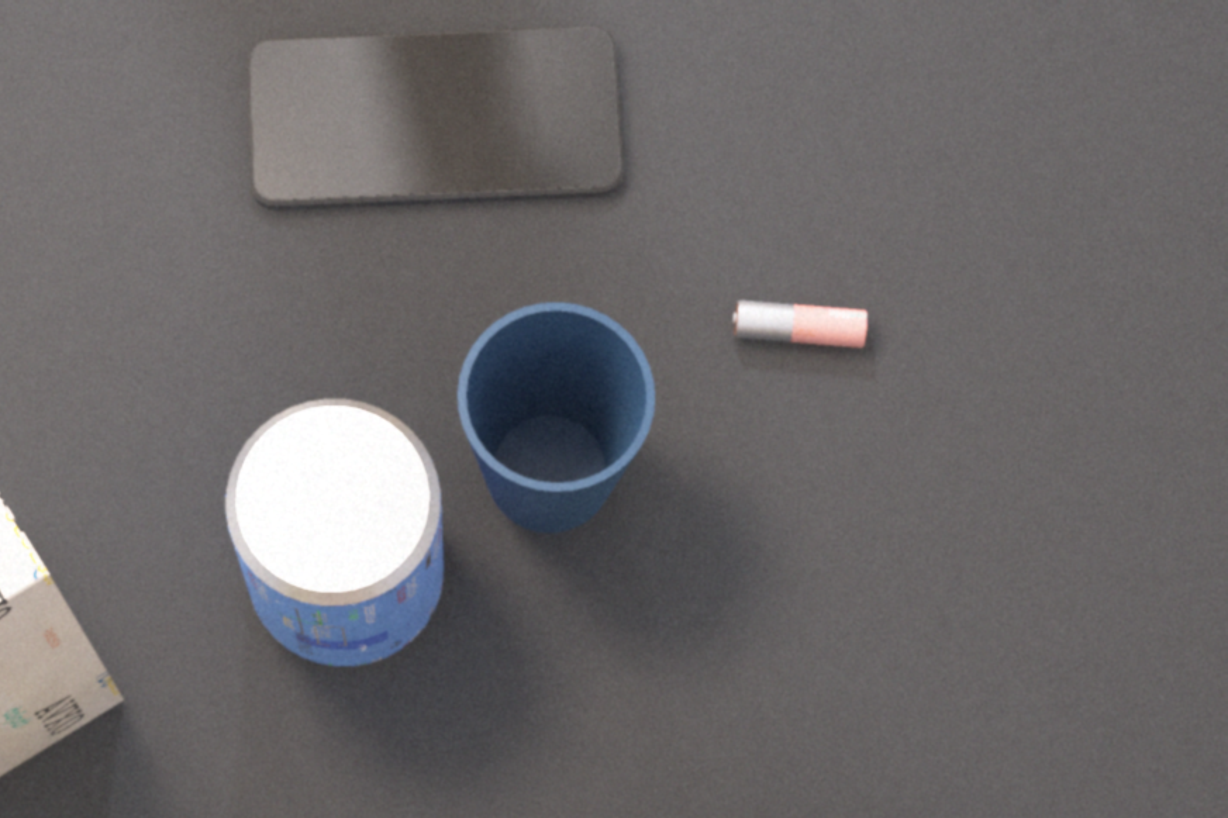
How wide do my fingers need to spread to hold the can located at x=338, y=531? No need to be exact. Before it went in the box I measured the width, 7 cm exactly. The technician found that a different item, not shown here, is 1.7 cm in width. 7 cm
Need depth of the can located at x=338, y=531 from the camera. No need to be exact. 98 cm
